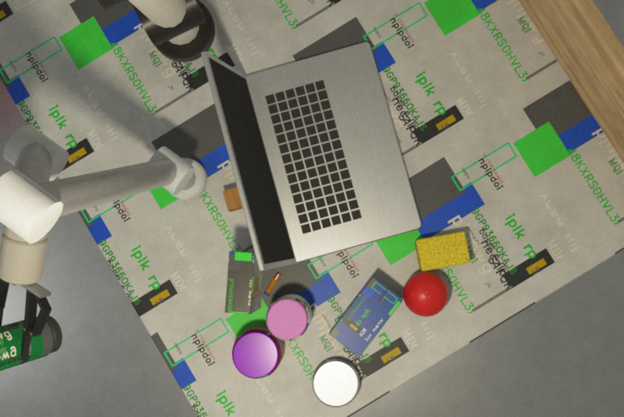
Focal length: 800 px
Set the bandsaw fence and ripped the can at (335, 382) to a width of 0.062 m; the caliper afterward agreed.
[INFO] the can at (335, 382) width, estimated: 0.062 m.
